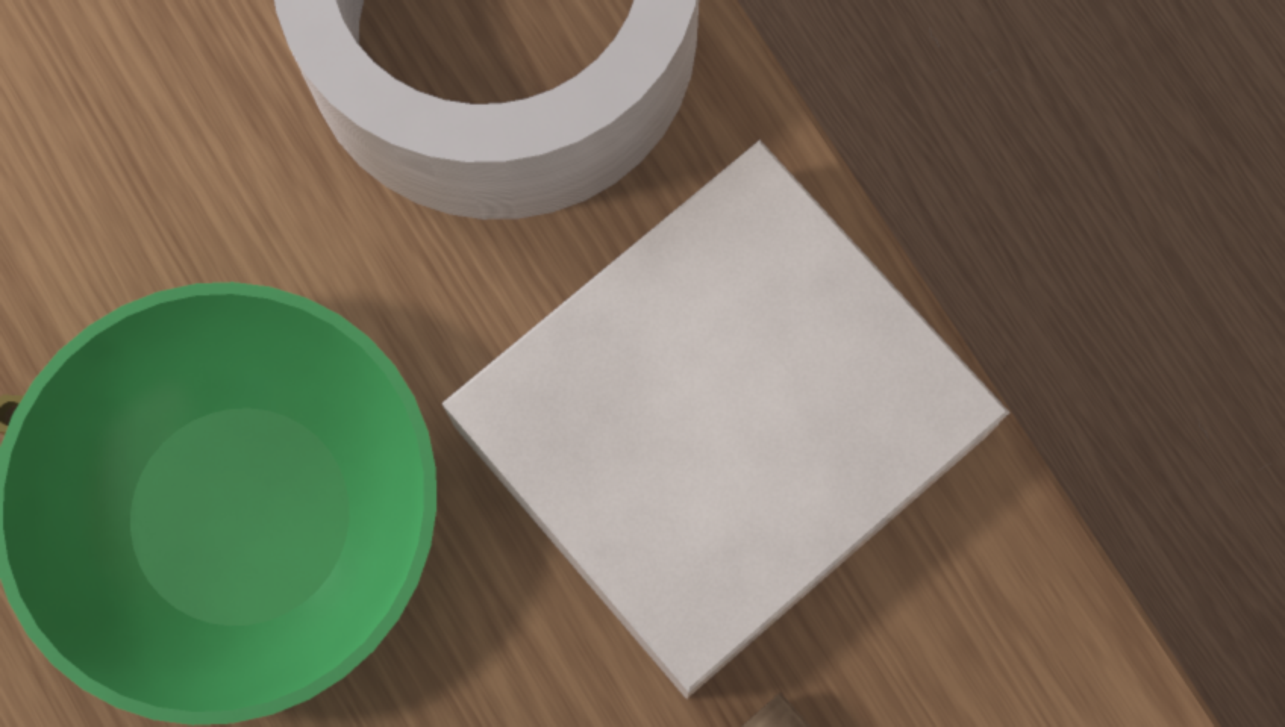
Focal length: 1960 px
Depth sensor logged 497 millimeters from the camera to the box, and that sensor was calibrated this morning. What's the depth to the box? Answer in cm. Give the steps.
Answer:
Depth ≈ 49.7 cm (your figure)
Answer: 49.7 cm
